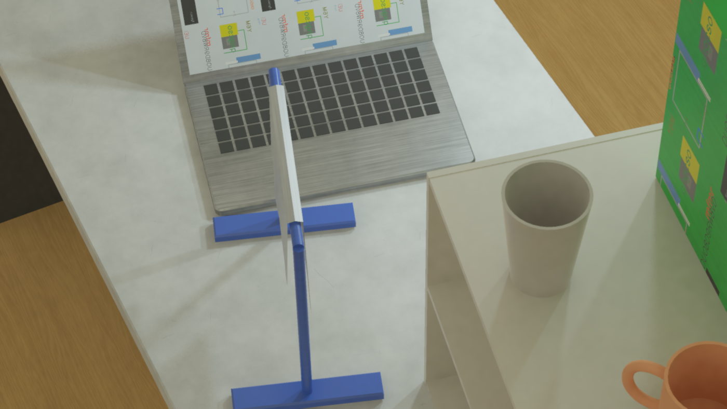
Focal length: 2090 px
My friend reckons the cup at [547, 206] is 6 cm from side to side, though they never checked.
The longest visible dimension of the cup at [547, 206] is 13 cm.
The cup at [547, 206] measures 7 cm across.
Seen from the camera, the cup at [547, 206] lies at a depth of 186 cm.
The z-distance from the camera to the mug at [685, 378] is 177 cm.
